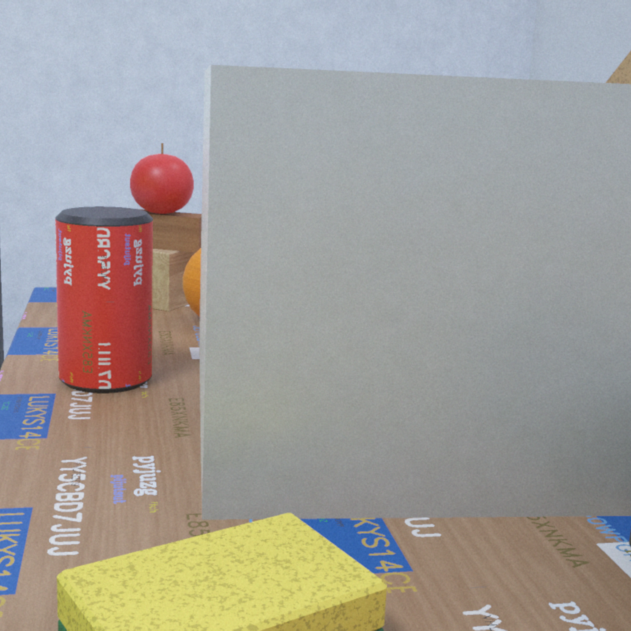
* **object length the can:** 13 centimeters
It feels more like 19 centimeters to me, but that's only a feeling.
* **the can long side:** 13 centimeters
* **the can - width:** 6 centimeters
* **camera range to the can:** 61 centimeters
